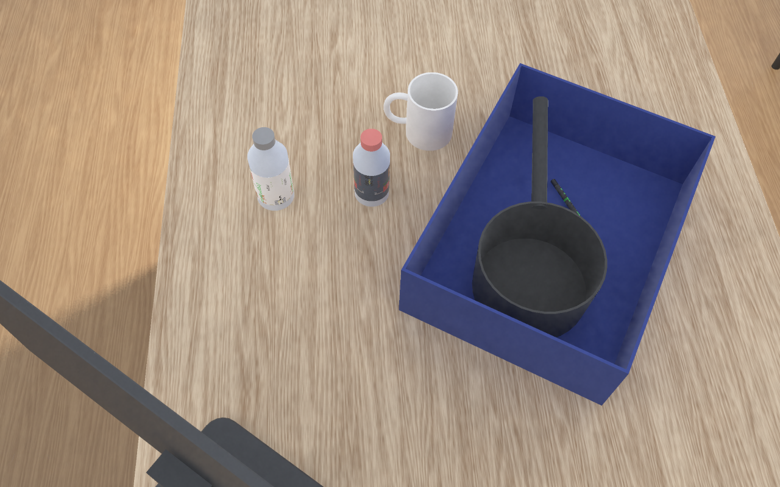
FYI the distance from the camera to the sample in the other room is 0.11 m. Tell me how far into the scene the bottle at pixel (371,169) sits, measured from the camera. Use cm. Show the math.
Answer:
Real span ≈ 5.1 cm
Edge pixels: (353, 167), (389, 167)
Span in the image = 389 - 353 = 36 px
Focal length ≈ 740 px
Depth = focal length · real span / span in the image = 740 · 5.1 / 36 = 104.8 cm
